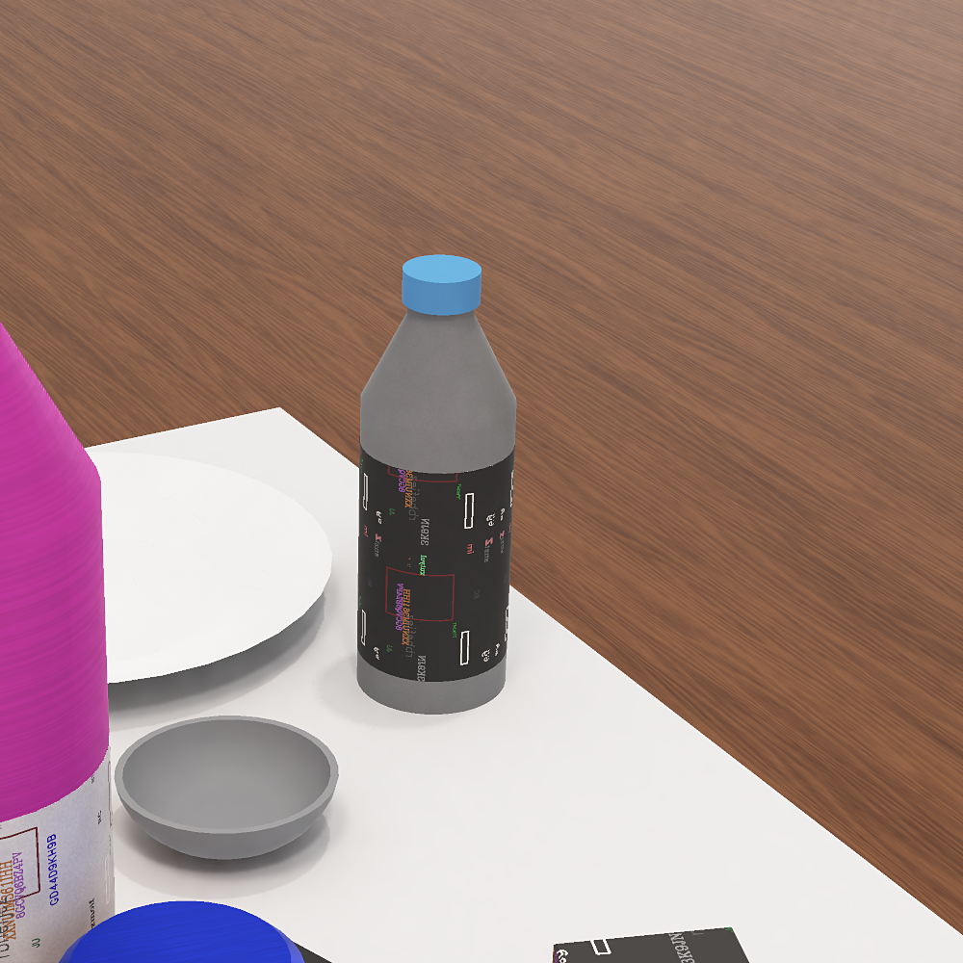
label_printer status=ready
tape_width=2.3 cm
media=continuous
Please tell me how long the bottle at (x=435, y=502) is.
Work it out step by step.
Distance ≈ 103.4 cm
Opposite edges: (432, 714), (441, 255)
Size in the image = sqrt((441 - 432)^2 + (714 - 255)^2) = 459 px
Focal length ≈ 2660 px
True size = distance * size in the image / focal length = 103.4 * 459 / 2660 = 17.8 cm
